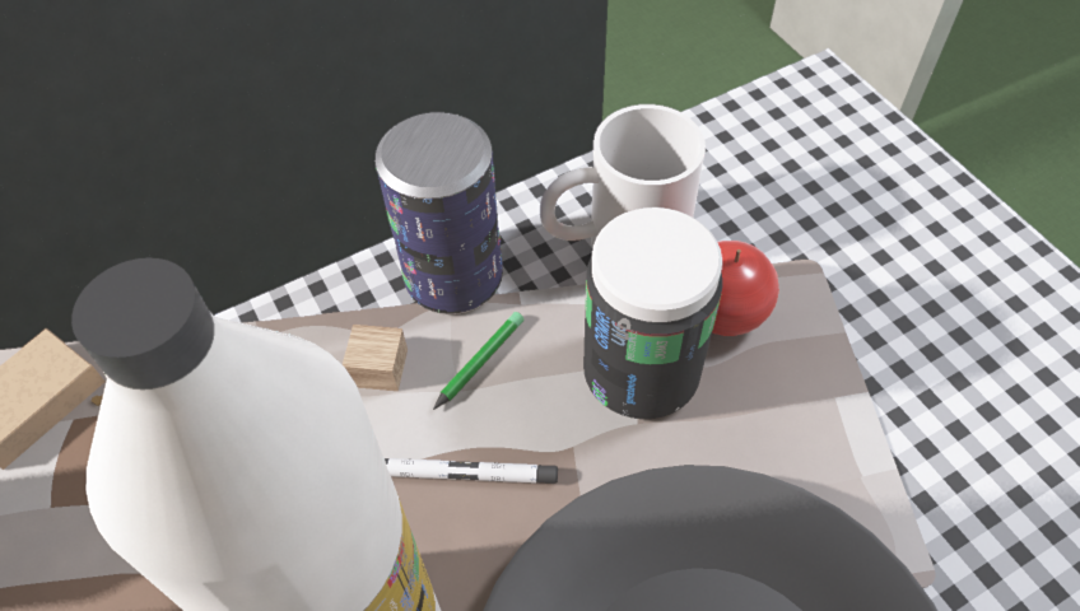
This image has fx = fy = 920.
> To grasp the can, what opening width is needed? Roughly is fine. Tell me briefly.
Just about 6cm.
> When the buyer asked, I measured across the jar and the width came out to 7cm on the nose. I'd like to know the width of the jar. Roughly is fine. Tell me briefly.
The answer is 7cm.
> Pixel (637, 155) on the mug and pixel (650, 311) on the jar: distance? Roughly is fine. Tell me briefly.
Straight line: 19cm.
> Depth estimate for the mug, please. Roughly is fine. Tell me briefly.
That's 62cm.
